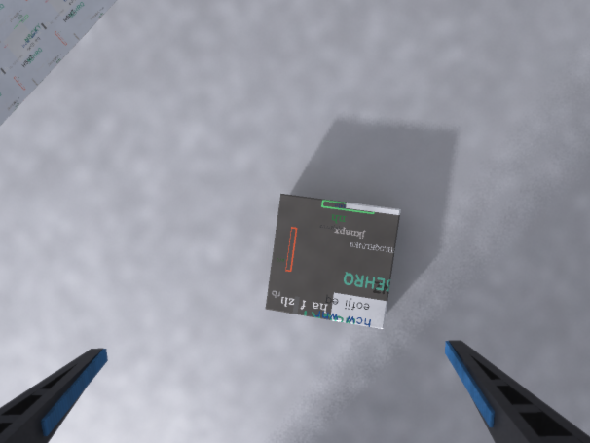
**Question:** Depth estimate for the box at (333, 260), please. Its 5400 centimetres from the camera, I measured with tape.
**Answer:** I think there's been a mix-up: it looks like 25 centimetres, not 5400 centimetres.

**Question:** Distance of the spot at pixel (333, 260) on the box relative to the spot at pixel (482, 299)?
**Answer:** 9 centimetres.

